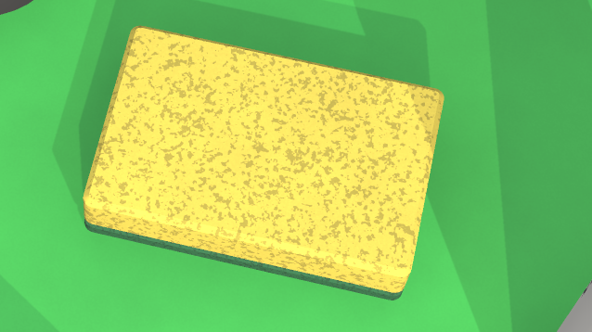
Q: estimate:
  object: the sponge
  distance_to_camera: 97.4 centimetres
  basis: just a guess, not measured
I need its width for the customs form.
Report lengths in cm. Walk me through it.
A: Distance from the camera ~ 57.6 cm
Edge pixels: (239, 266), (287, 57)
Size in pixels = sqrt((287 - 239)**2 + (266 - 57)**2) = 214 px
Focal length ~ 1660 px
Actual size = distance from the camera * size in pixels / focal length = 57.6 * 214 / 1660 = 7.4 cm
